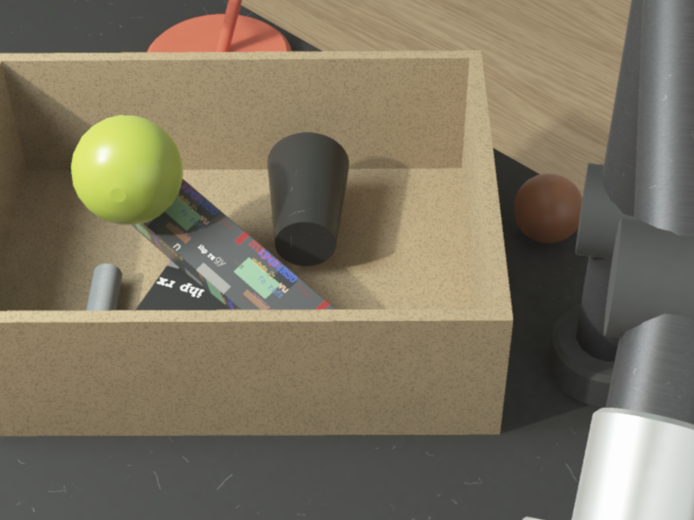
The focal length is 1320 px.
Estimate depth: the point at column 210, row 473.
approx. 0.924 m

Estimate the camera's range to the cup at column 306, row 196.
approx. 1.035 m

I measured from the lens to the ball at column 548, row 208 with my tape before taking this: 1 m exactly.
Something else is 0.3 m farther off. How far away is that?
1.3 m

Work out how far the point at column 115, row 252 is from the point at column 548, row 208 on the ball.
approx. 0.336 m

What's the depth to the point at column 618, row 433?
approx. 0.609 m

